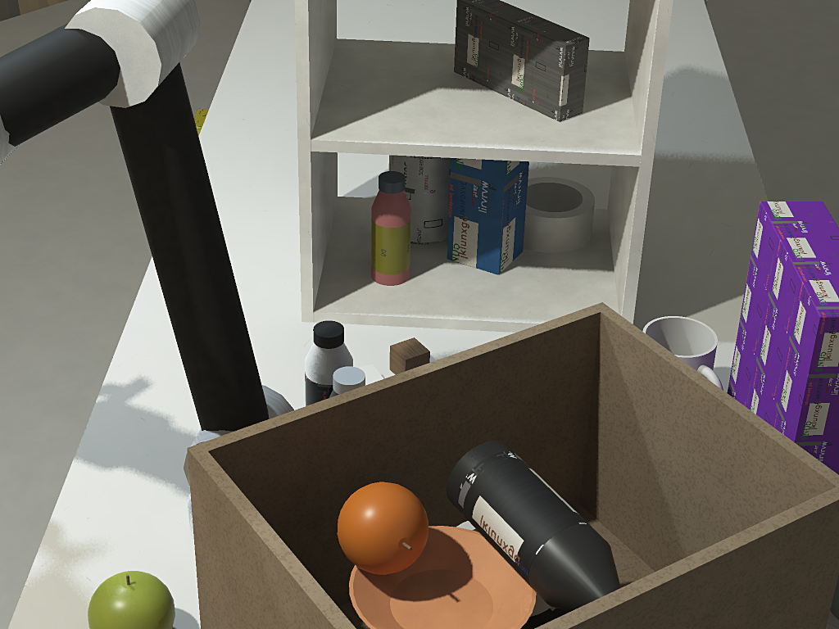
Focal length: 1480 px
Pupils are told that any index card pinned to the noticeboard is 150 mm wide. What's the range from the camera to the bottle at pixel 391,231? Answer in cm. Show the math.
True size: about 4.4 cm
Edge pixels: (371, 228), (410, 228)
Size in pixels = 410 - 371 = 39 px
Distance from the camera = focal length * true size / size in pixels = 1480 * 4.4 / 39 = 167.0 cm
